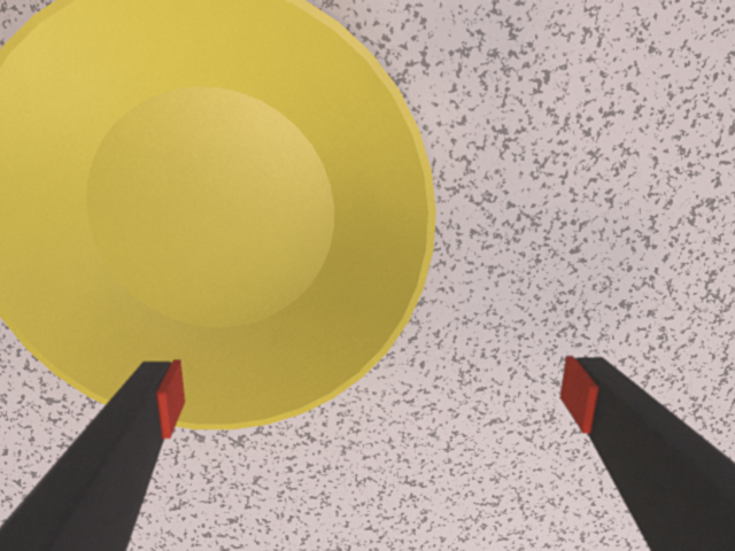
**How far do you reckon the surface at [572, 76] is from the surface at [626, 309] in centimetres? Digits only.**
10.5

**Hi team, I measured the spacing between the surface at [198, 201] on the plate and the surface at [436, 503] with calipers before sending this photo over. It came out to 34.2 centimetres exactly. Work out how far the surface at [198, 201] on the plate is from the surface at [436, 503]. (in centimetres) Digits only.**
34.2

